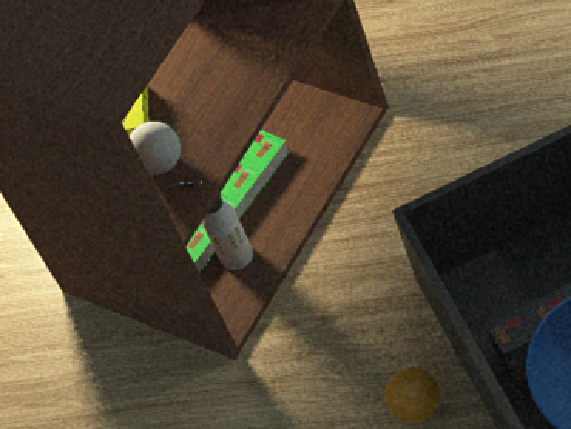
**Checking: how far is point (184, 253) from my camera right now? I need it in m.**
2.44

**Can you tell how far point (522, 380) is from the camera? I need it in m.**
2.48

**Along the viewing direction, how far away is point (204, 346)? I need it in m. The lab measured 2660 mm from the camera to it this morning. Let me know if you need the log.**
2.66

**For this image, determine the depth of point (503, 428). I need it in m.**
2.4

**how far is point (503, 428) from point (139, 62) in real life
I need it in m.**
0.62

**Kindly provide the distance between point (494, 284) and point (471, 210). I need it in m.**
0.12

